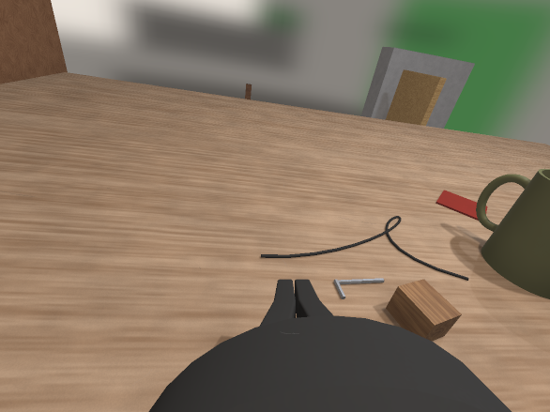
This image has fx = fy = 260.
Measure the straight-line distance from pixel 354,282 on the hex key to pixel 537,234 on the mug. Estimated: 192 mm.
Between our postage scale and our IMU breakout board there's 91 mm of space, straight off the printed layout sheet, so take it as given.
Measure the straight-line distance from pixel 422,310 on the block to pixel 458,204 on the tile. Somewhere around 310 mm.
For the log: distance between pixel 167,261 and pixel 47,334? They're about 88 mm apart.
